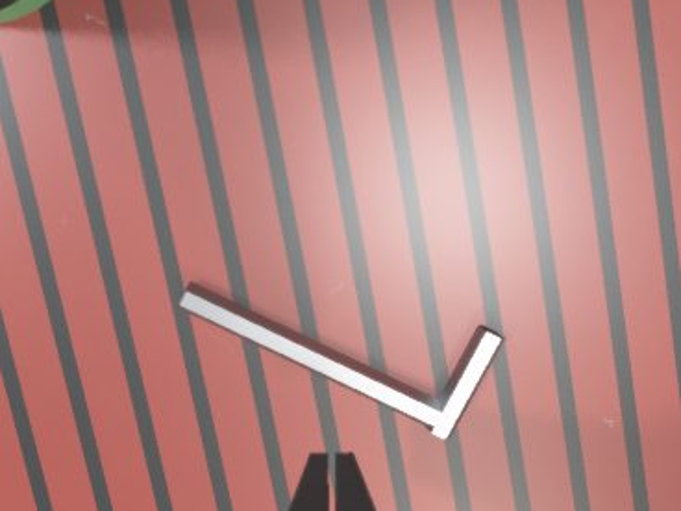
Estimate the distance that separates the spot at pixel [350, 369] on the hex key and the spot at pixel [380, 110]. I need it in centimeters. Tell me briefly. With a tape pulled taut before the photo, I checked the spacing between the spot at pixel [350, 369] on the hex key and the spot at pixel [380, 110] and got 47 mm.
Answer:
It's 4.7 cm, as stated.
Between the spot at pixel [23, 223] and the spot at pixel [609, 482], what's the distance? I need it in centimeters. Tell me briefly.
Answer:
Straight line: 12 cm.
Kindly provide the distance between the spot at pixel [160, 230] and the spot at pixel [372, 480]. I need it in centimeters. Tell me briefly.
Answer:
It comes to 6.2 cm.
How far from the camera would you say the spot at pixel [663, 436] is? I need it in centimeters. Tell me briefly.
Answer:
It's 18.9 cm away.
